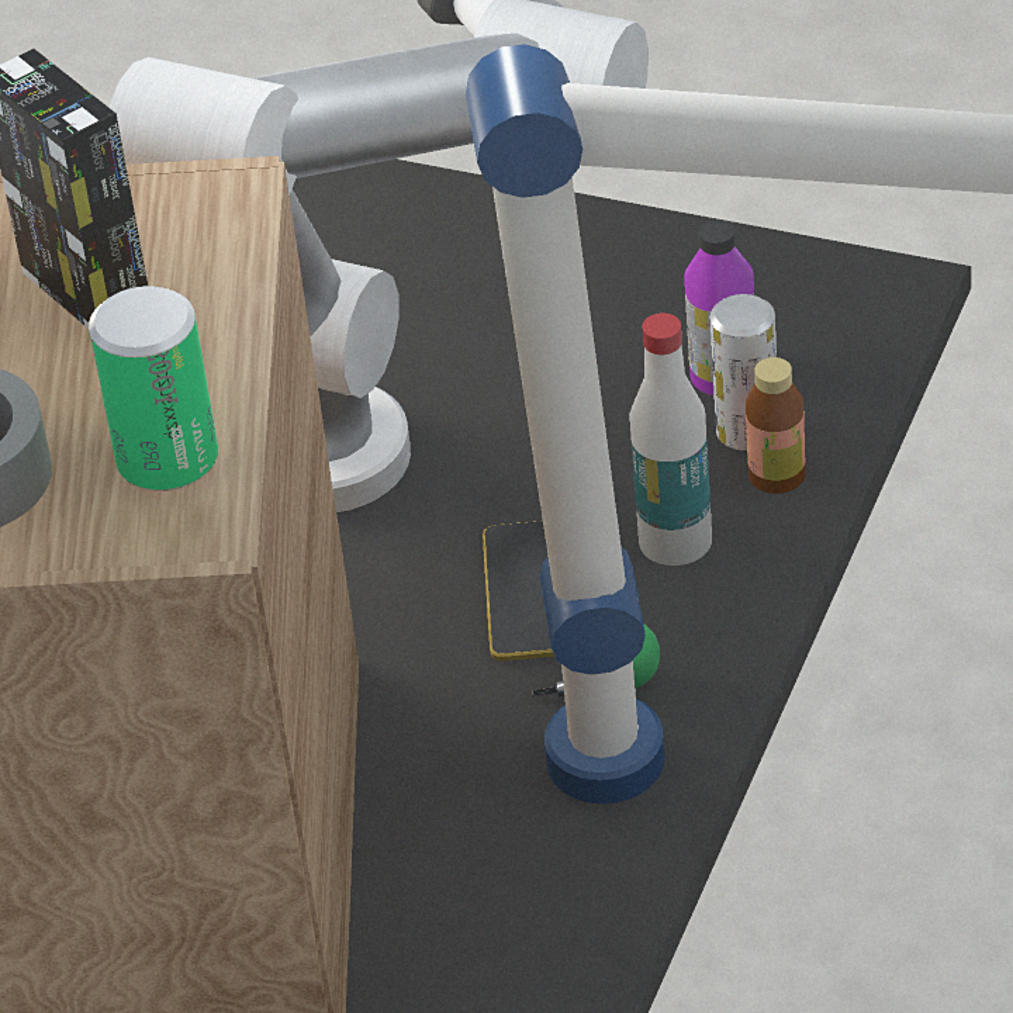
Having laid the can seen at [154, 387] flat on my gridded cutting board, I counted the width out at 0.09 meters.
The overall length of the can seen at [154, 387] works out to 0.18 meters.
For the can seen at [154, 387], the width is 0.09 meters.
